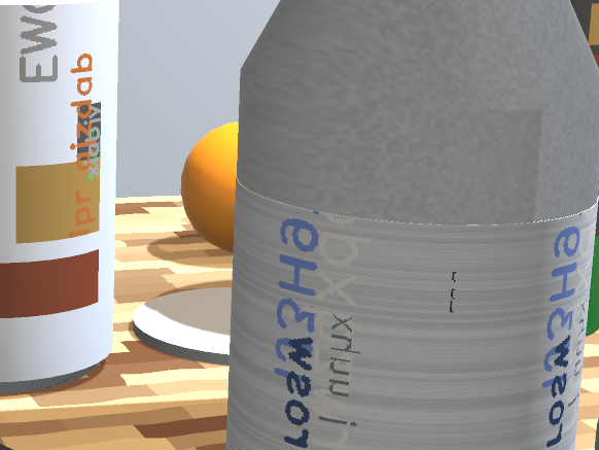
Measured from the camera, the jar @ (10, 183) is 54.1 cm away.
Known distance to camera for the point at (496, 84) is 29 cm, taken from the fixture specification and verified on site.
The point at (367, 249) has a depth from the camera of 29.4 cm.
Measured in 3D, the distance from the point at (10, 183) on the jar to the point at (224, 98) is 317.2 cm.
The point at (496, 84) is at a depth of 29 cm.
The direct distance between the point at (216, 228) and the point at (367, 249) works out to 44.3 cm.
